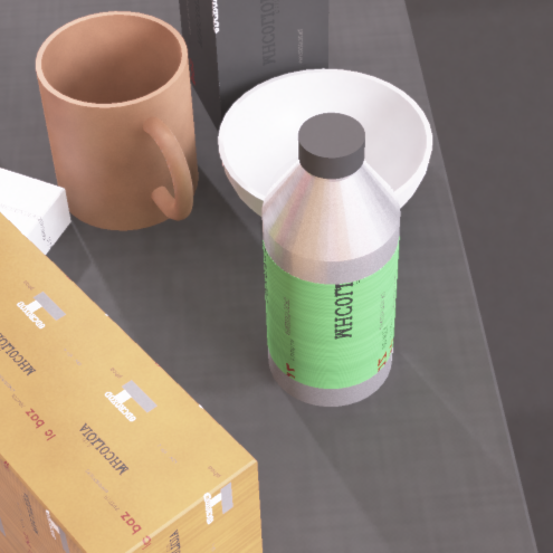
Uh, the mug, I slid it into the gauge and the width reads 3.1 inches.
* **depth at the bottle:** 24.7 inches
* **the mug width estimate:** 3.1 inches
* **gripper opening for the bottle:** 2.4 inches
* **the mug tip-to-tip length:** 4.8 inches
